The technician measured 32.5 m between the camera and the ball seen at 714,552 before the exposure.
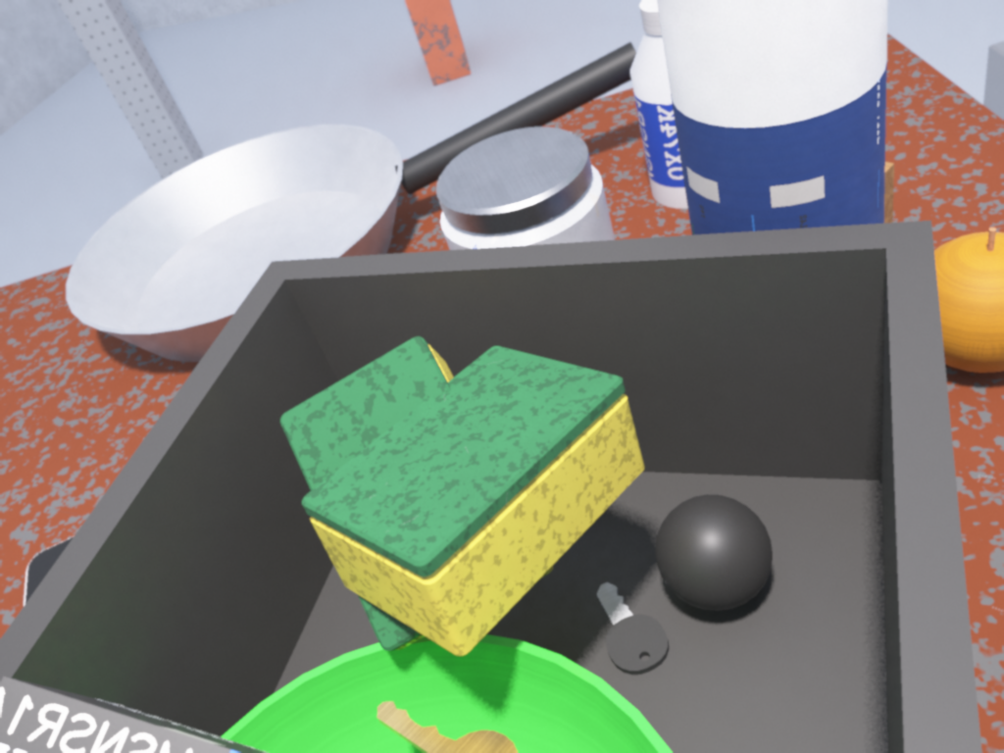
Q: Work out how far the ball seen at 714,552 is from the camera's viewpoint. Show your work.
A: 32.5 m can't be right, so I'll go by the picture.
Physical size: about 4.1 cm
Endpoints: (655, 552), (772, 552)
Size in the image = 772 - 655 = 117 px
Focal length: about 890 px
Depth = focal length * physical size / size in the image = 890 * 4.1 / 117 = 31.2 cm
